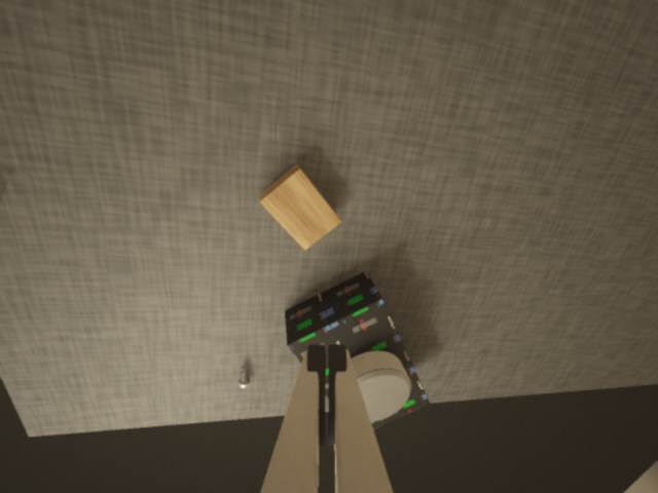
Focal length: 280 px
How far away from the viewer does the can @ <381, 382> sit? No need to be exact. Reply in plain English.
About 12 in.
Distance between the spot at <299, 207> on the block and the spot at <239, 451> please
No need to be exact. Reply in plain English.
approx 82 in
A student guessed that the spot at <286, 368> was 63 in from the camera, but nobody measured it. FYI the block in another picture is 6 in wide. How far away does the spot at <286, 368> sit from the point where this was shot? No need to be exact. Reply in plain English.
The depth is 16 in.
